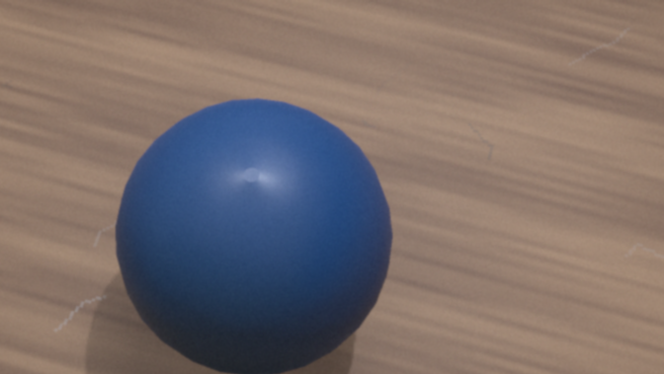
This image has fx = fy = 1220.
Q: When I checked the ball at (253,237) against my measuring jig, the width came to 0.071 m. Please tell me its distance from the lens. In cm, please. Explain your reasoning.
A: Real span ≈ 7.1 cm, as given
Edge pixels: (125, 189), (382, 285)
Span in pixels = √((382 − 125)² + (285 − 189)²) = 274 px
Distance from the camera = focal length × real span ÷ span in pixels = 1220 × 7.1 ÷ 274 = 31.6 cm
